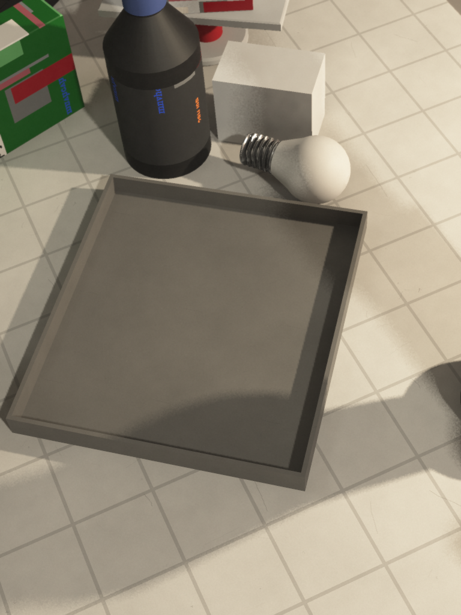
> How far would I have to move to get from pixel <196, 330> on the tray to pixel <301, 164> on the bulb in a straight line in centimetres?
14 cm
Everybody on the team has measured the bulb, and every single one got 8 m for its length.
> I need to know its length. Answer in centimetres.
It looks closer to 8 cm, so I'd double-check that 8 m.
